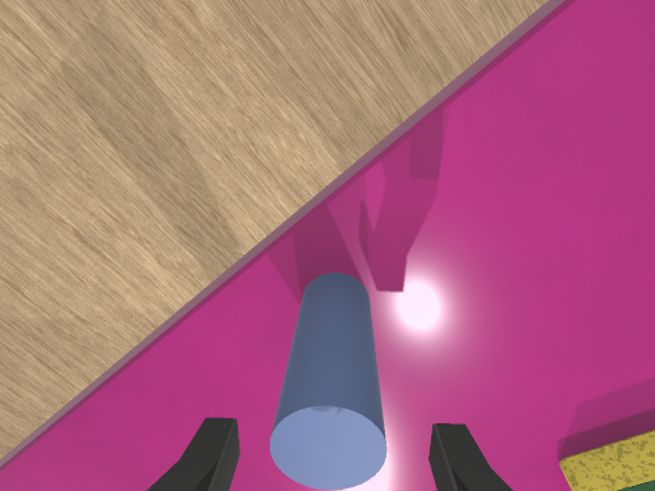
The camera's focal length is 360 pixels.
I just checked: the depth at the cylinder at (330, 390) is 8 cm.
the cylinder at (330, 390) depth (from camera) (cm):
8
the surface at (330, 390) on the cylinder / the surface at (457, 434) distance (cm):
4.2
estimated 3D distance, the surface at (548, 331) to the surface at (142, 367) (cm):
16.9
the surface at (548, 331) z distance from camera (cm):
14
